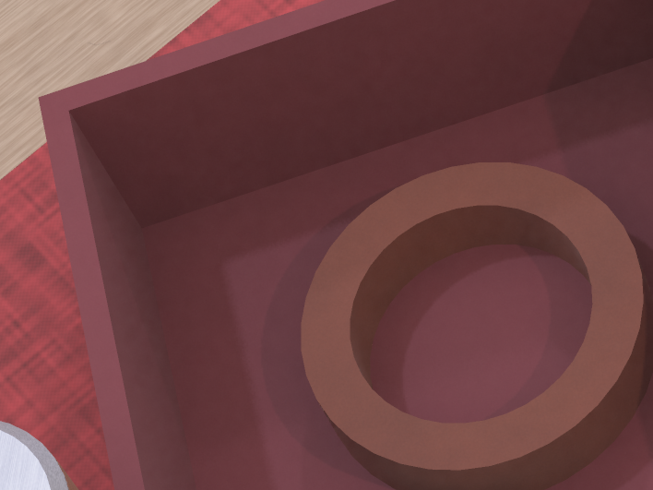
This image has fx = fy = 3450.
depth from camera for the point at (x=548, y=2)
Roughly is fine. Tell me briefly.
Approximately 1.07 m.
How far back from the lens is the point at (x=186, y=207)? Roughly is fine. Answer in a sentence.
That's 1.12 m.
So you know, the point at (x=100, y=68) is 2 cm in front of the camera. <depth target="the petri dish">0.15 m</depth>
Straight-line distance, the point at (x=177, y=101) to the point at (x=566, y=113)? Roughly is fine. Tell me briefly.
0.13 m
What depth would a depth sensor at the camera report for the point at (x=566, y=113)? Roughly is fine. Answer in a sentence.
Its depth is about 1.11 m.
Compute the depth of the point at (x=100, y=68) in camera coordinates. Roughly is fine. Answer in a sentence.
Roughly 2.03 m. The 2 cm figure must have the wrong number or unit.
